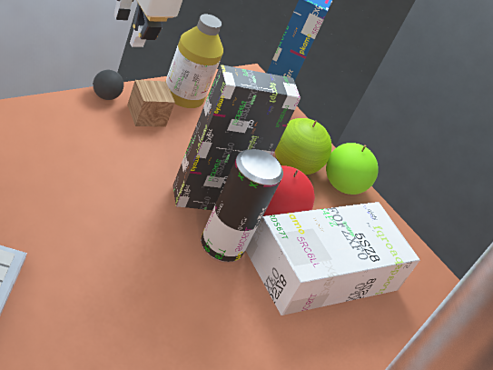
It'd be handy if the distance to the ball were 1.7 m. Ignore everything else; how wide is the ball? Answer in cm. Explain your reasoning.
Depth ~ 97.8 cm
Edge pixels: (93, 85), (123, 85)
Size in the image = 123 - 93 = 30 px
Focal length ~ 760 px
Actual size = depth * size in the image / focal length = 97.8 * 30 / 760 = 3.9 cm
